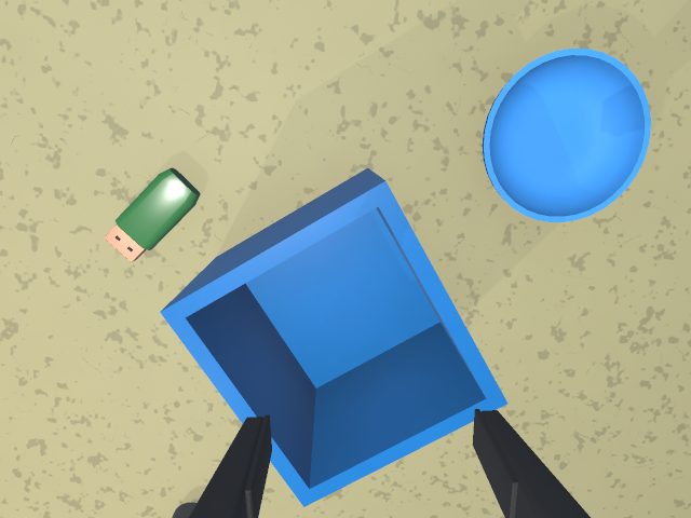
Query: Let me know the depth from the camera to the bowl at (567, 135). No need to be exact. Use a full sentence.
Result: Seen from the camera, the bowl at (567, 135) lies at a depth of 24 cm.
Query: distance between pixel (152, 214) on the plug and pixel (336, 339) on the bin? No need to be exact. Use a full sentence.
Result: The vector from pixel (152, 214) on the plug to pixel (336, 339) on the bin has a length of 12 cm.
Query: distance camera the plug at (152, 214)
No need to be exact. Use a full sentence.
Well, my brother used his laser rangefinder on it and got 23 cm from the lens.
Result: The camera sees the plug at (152, 214) at a depth of 23 cm.
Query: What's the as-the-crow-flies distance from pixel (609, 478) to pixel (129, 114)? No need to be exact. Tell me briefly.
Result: As the crow flies, pixel (609, 478) to pixel (129, 114) is 36 cm.
